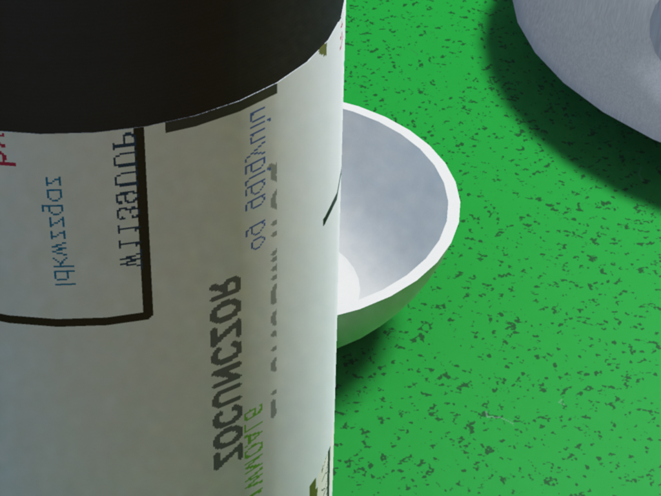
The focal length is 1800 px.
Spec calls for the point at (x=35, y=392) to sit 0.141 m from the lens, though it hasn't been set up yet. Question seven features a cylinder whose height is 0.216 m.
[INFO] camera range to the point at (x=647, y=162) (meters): 0.538
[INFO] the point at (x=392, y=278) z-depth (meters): 0.473
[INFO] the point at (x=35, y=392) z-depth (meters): 0.291
